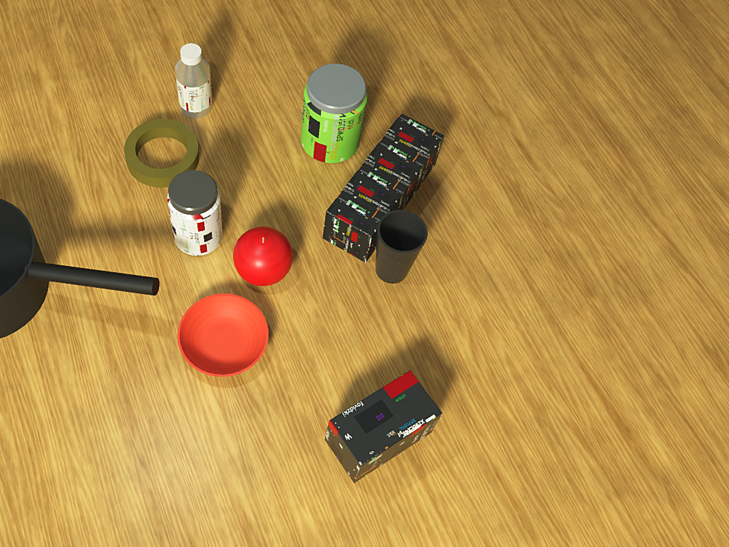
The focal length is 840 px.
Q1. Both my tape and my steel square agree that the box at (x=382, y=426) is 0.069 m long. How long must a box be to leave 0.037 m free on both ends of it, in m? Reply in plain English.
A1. That would be 0.143 m.

